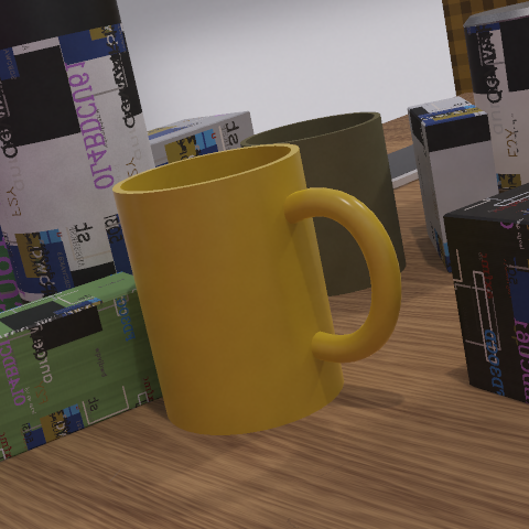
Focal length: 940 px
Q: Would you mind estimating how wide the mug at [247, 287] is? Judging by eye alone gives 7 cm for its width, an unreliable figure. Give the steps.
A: Distance from the camera ≈ 32.8 cm
Endpoints: (143, 314), (395, 253)
Size in the image = √((395 - 143)² + (314 - 253)²) = 259 px
True size = distance from the camera × size in the image / focal length = 32.8 × 259 / 940 = 9.0 cm
